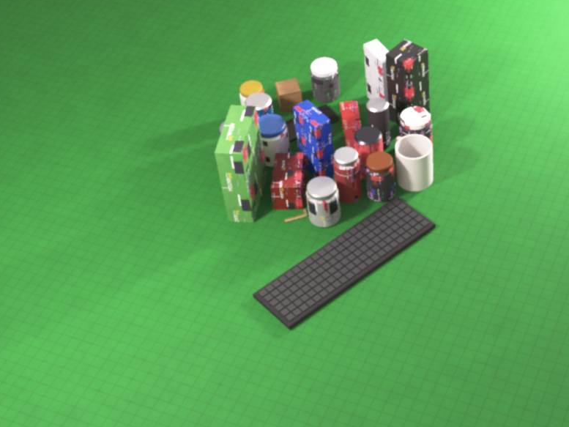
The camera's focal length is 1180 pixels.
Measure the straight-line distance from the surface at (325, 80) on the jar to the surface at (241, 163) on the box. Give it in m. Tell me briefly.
Estimated: 0.47m.
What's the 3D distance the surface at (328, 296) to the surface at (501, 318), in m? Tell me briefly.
Looks like 0.37m.
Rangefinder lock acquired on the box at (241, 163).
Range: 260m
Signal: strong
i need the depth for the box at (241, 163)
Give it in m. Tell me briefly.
260m can't be right. It looks like about 2.66m.
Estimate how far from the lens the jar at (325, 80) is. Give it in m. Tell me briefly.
Estimated at 3.01m.
